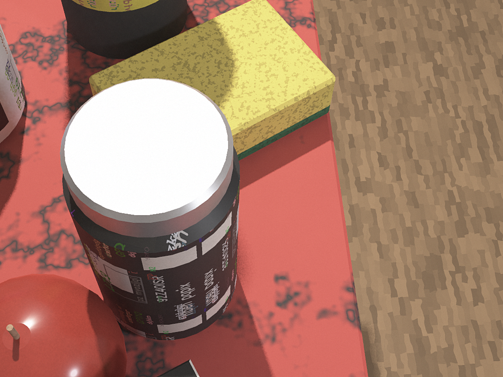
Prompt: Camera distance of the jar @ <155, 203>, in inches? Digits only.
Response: 9.6

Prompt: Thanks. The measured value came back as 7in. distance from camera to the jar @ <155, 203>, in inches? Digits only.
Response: 7

